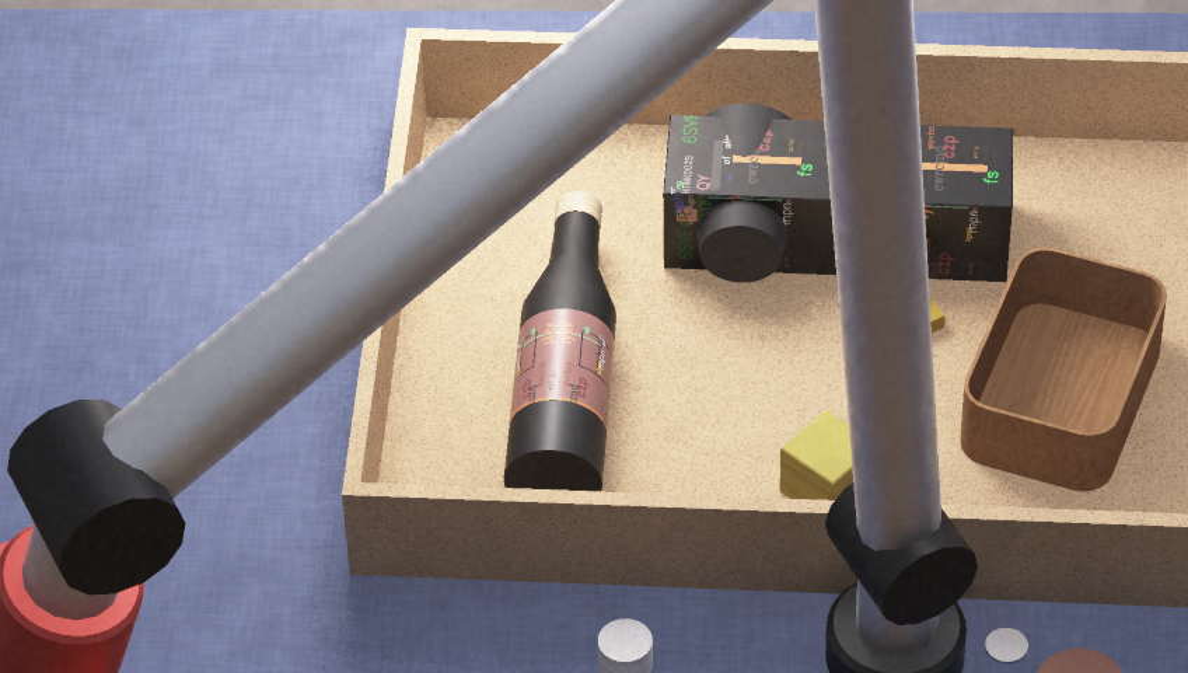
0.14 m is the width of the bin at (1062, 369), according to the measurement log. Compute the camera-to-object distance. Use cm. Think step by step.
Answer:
Real size = 14.0 cm (from the question)
Edge pixels: (983, 337), (1141, 399)
Size in the image = √((1141 − 983)² + (399 − 337)²) = 170 px
Focal length ≈ 4090 px
Distance from the camera = focal length × real size ÷ size in the image = 4090 × 14.0 ÷ 170 = 336.8 cm
